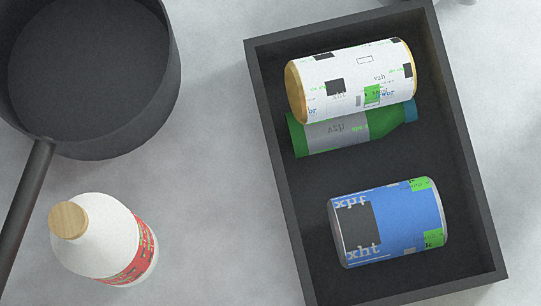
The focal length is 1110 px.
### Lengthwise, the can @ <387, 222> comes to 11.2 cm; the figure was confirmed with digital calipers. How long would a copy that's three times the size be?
33.6 cm

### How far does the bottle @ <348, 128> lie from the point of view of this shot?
115.1 cm

